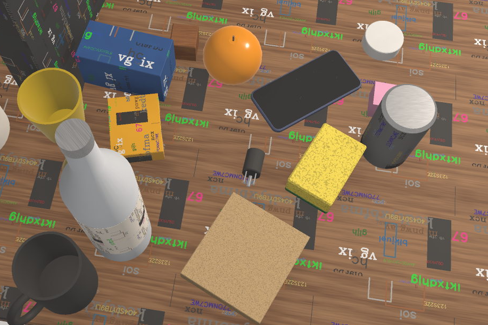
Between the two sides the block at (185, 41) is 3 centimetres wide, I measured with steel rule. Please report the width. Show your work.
Physical span = 3.0 cm (given)
There's nothing to calculate: the width is 3.0 cm.
